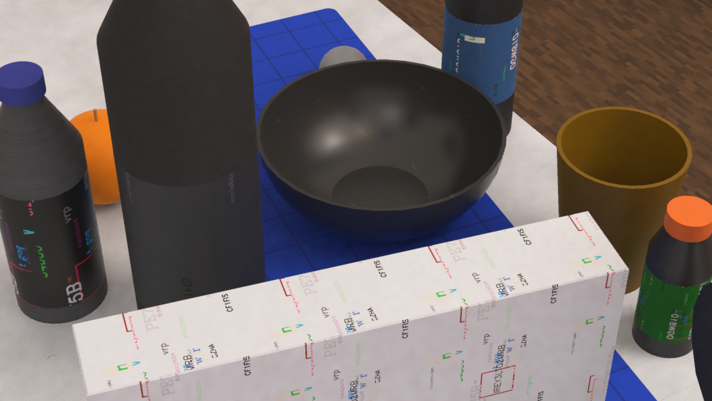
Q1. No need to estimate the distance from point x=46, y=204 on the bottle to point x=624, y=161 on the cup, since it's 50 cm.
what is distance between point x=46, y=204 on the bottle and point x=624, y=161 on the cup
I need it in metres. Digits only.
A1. 0.5

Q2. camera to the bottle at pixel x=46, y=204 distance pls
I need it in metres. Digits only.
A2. 1.025

